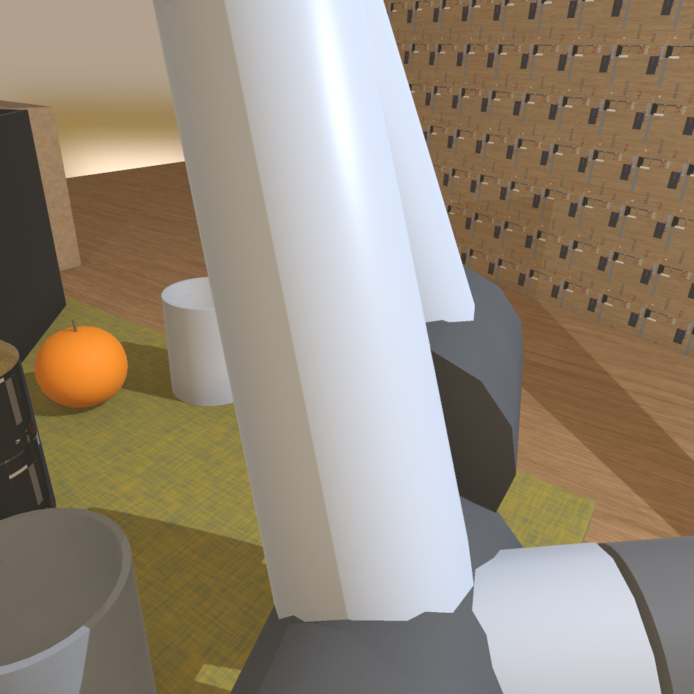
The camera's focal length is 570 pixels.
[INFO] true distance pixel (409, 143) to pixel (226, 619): 10.5 inches
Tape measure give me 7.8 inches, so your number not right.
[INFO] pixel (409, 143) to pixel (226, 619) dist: 7.8 inches
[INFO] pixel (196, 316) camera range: 13.6 inches
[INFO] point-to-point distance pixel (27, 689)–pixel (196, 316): 9.3 inches
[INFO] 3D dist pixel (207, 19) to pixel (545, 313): 79.8 inches
